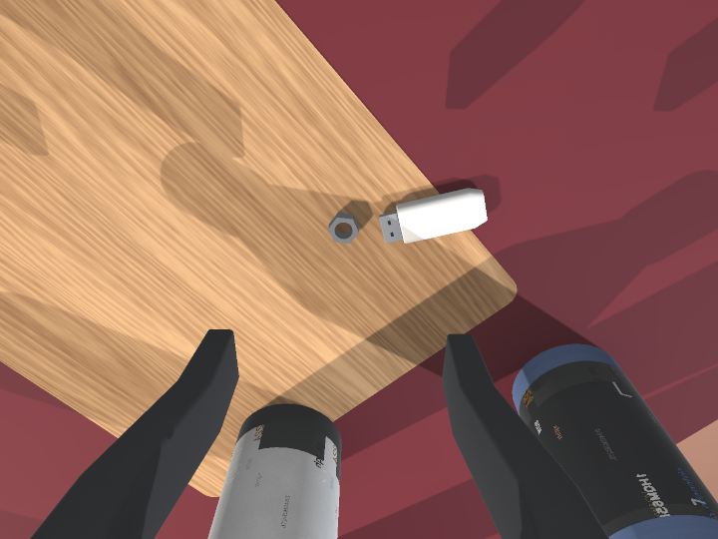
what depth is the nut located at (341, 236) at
Roughly 24 centimetres from the viewpoint.
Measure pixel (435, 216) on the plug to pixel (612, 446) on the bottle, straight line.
About 12.6 centimetres, straight-line.
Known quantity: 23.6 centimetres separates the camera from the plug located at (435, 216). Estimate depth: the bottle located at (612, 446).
The camera is 21.7 centimetres from the bottle located at (612, 446).
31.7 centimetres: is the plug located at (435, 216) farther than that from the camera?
no
